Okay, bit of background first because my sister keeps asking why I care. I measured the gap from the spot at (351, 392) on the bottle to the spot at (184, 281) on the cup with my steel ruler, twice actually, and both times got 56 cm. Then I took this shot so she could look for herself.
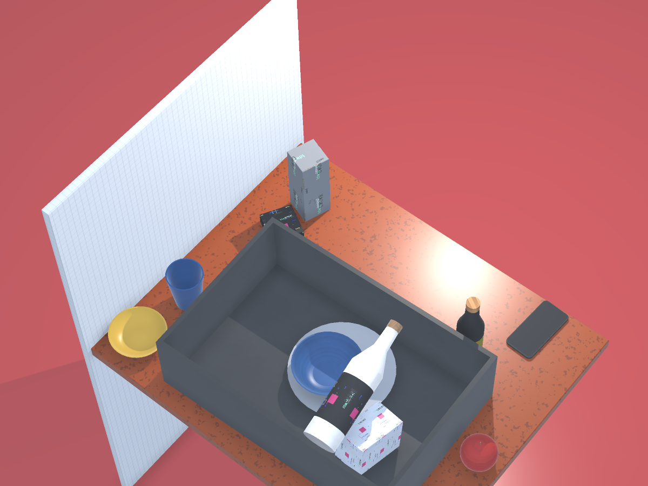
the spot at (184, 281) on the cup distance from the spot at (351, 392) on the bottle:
56 cm.
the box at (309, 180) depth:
366 cm.
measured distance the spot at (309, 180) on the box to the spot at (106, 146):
135 cm.
